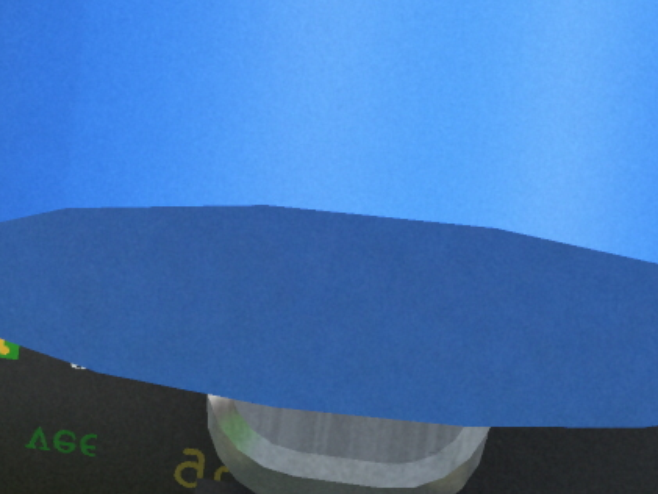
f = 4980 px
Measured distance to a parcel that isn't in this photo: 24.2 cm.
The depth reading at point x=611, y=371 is 50.6 cm.
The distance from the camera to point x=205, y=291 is 49 cm.
